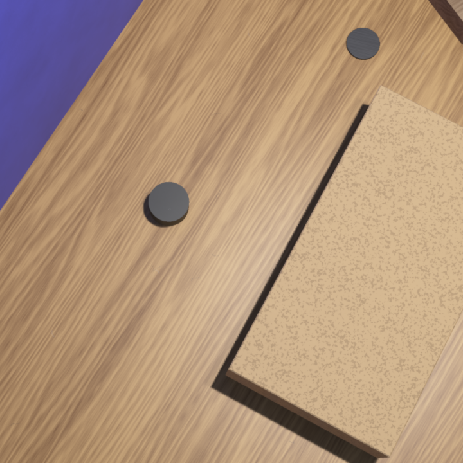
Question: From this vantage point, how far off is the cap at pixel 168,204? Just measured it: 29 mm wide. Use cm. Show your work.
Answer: True span ≈ 2.9 cm (given)
Edge pixels: (148, 204), (188, 204)
Span in the image = 188 - 148 = 40 px
Focal length ≈ 1130 px
Distance = focal length * true span / span in the image = 1130 * 2.9 / 40 = 81.9 cm
